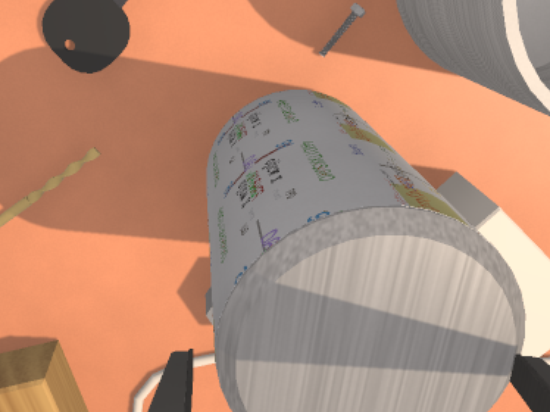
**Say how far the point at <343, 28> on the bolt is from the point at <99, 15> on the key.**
Straight line: 8.4 centimetres.

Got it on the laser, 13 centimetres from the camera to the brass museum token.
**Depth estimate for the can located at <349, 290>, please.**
The depth is 12.3 centimetres.

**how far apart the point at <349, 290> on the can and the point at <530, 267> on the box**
The distance is about 12.6 centimetres.

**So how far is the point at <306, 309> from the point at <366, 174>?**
Around 3.5 centimetres.

